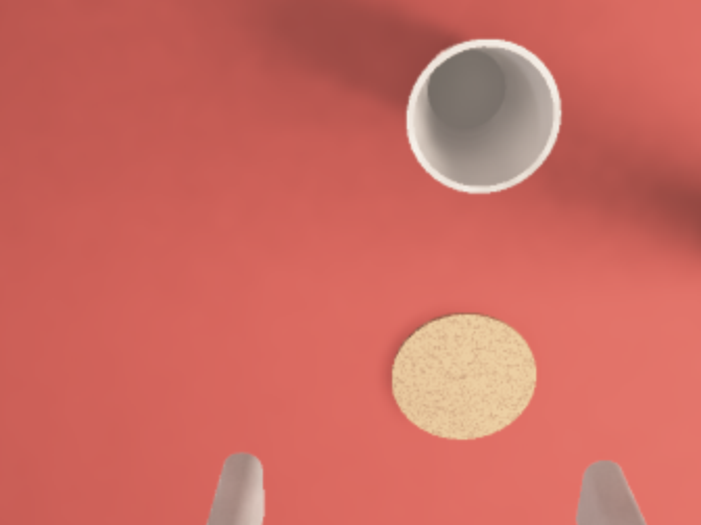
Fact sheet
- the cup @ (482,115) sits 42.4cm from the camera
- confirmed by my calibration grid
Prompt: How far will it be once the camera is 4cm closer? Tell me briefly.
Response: It works out to 38.4cm.

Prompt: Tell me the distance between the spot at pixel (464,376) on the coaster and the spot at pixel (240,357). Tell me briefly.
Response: Straight line: 14.6cm.

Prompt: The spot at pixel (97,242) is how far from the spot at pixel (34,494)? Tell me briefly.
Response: 20.7cm

